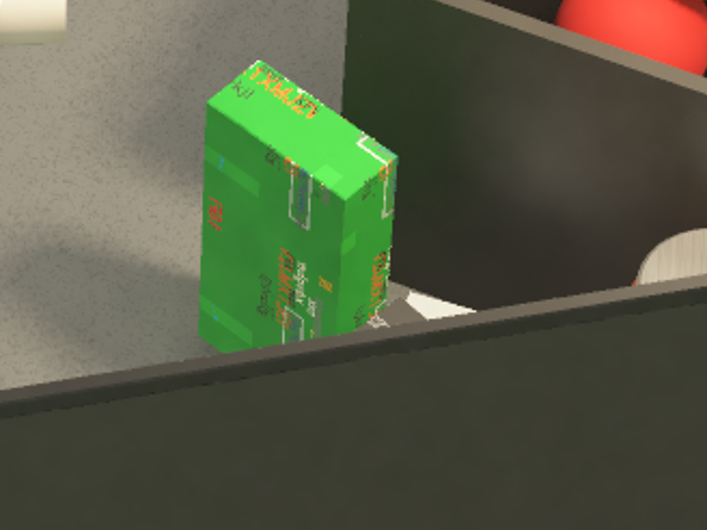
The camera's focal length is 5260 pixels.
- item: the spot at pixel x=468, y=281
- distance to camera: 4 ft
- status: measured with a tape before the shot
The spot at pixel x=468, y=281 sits 4 ft from the camera.
